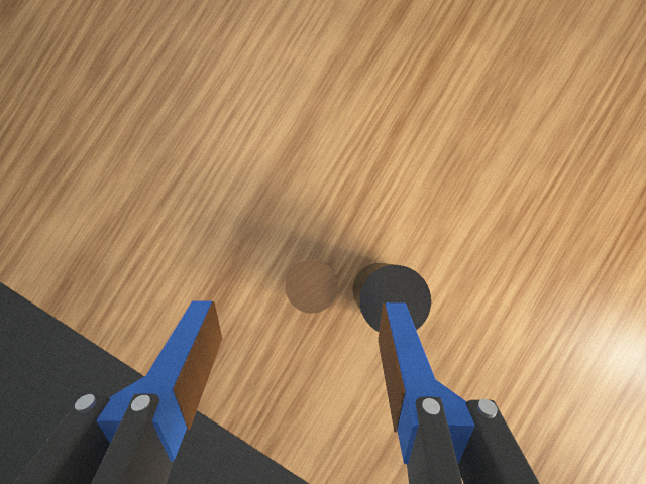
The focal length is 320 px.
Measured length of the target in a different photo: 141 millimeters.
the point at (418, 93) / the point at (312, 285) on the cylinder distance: 204 millimeters
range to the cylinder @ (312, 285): 235 millimeters
